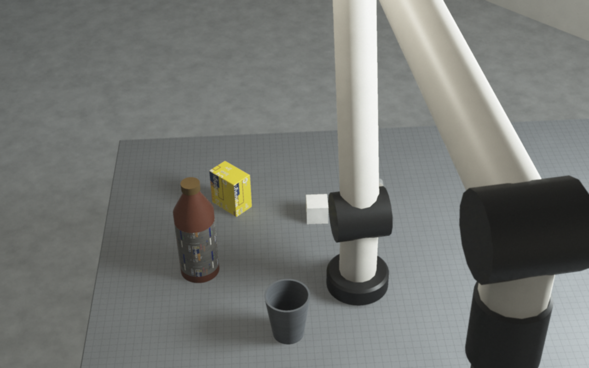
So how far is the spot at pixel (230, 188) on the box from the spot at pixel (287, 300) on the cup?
Around 27.8 centimetres.
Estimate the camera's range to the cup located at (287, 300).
Its depth is about 137 centimetres.
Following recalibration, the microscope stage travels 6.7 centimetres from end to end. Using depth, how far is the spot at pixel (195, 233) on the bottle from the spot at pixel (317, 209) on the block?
Somewhere around 25.4 centimetres.
